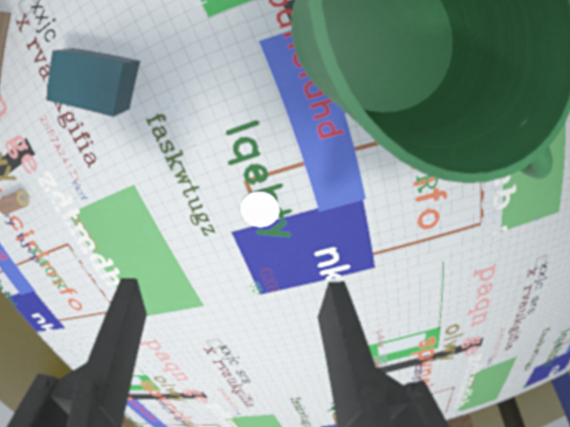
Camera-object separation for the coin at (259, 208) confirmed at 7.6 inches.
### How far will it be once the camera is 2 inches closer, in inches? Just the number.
5.6

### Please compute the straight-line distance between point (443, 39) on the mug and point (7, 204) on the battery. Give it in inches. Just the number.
12

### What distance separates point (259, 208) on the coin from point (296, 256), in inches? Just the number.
1.7

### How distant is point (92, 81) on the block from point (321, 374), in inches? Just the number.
11.8

